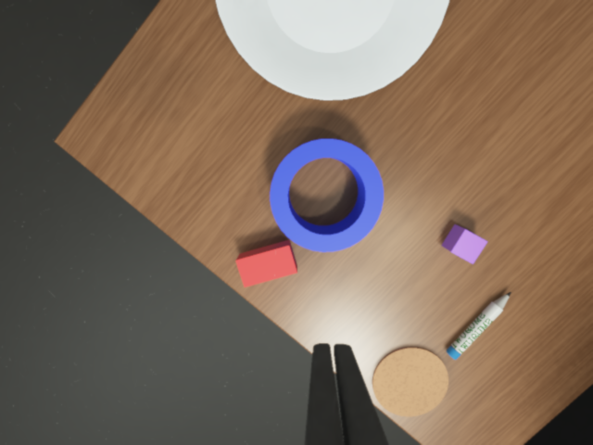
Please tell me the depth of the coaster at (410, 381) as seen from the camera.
About 453 millimeters.

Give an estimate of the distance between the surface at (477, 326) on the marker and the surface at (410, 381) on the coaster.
About 103 millimeters.

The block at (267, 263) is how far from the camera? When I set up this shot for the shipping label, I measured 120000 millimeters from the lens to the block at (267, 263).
About 403 millimeters, going by the photo. Is 120000 millimeters a typo?

